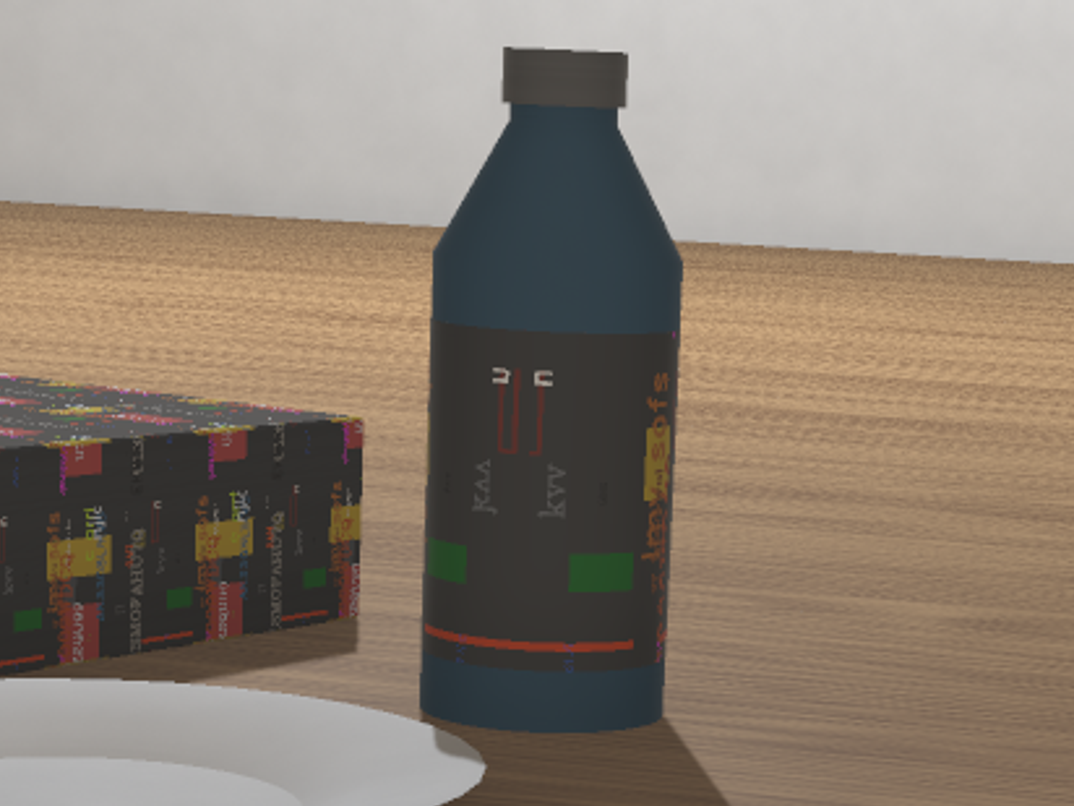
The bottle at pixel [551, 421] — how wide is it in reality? approx. 0.059 m
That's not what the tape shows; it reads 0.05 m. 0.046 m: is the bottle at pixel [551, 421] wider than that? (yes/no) yes
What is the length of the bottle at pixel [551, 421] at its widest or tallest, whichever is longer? approx. 0.136 m
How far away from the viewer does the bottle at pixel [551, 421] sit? approx. 0.668 m
